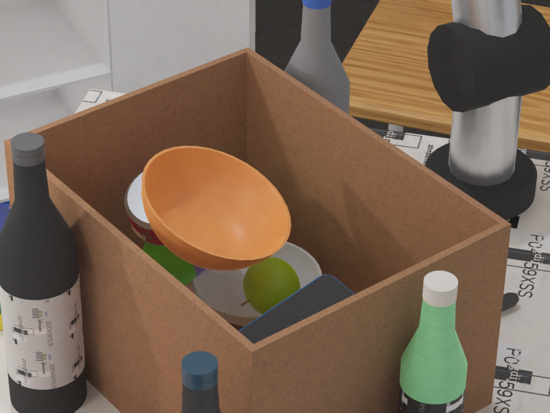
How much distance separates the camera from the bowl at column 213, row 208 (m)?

1.77

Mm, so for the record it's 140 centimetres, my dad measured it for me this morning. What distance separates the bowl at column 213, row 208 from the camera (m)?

1.4

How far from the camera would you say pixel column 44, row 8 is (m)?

2.51

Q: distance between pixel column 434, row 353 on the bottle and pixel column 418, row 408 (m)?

0.05

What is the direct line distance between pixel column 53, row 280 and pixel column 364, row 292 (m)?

0.24

